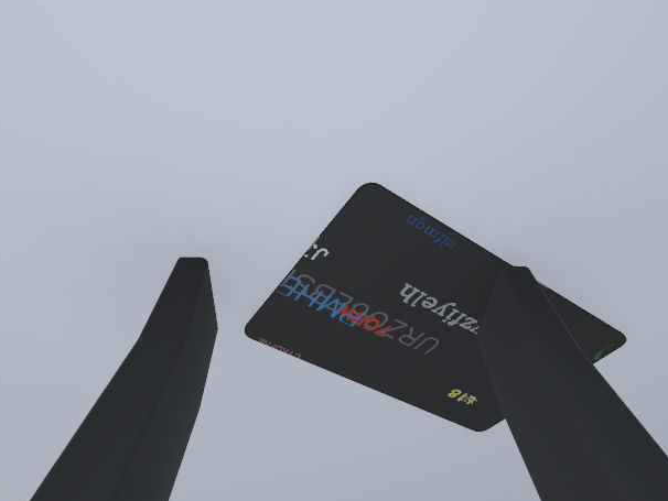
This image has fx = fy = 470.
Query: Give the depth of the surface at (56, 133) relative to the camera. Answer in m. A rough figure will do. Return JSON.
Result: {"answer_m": 0.09}
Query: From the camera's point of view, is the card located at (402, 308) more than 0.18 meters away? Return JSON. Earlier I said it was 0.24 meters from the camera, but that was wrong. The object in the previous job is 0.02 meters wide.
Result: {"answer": false}
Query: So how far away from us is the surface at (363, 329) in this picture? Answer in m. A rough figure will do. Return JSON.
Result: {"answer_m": 0.12}
